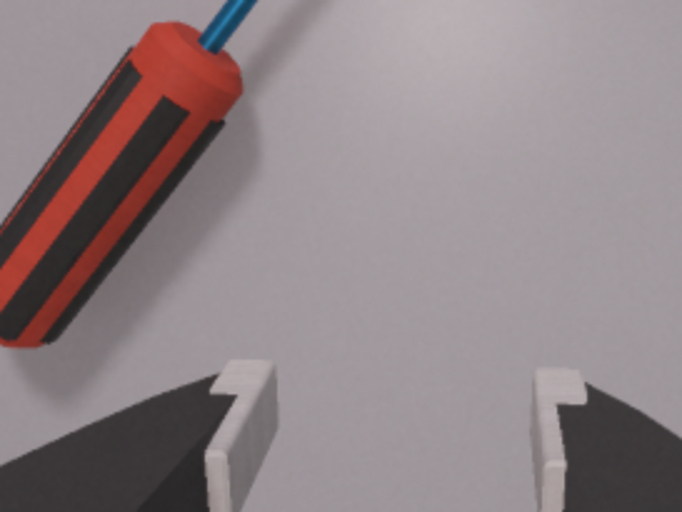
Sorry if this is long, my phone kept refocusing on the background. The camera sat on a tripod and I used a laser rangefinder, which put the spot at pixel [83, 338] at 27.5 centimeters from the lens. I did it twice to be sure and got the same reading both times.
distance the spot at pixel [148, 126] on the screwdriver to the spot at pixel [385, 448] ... 12.2 centimeters
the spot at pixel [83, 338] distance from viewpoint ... 27.5 centimeters
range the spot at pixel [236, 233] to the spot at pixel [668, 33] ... 13.6 centimeters
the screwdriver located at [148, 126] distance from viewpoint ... 22 centimeters
